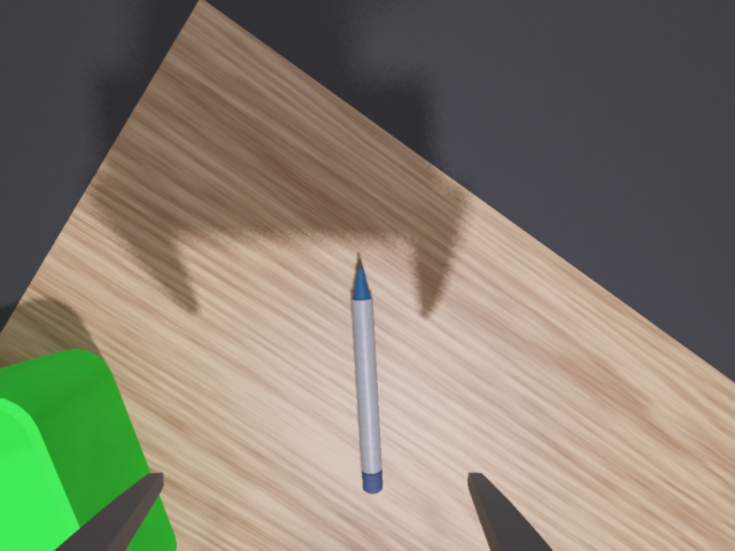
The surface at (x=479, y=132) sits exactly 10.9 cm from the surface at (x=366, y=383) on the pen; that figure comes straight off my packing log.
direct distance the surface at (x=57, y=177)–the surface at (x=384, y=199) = 12.9 cm
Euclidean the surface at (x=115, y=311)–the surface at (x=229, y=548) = 11.6 cm
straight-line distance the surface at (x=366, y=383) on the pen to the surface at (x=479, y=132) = 10.9 cm
